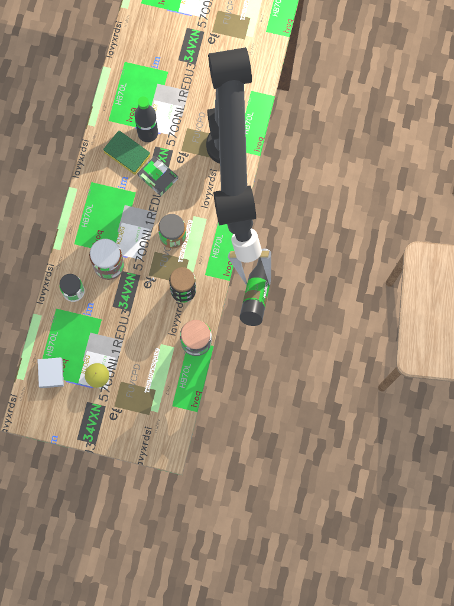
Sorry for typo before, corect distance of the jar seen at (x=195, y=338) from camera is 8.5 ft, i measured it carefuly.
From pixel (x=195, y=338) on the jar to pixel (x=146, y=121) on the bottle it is 1.7 ft.
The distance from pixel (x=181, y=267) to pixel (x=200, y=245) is 0.5 ft.
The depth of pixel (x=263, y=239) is 11.4 ft.
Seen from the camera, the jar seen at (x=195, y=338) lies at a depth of 8.5 ft.
